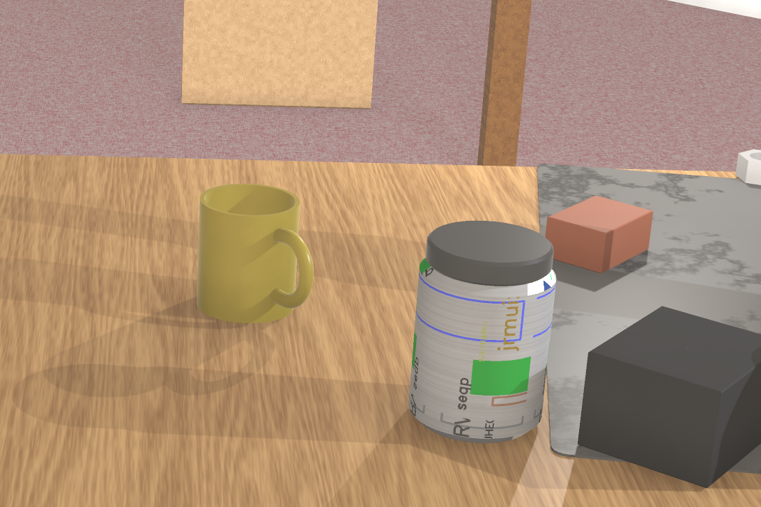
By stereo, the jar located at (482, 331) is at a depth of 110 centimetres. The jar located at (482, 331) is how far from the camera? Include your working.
Depth ≈ 110.0 cm (as stated)
There's nothing to calculate: the depth is 110.0 cm.
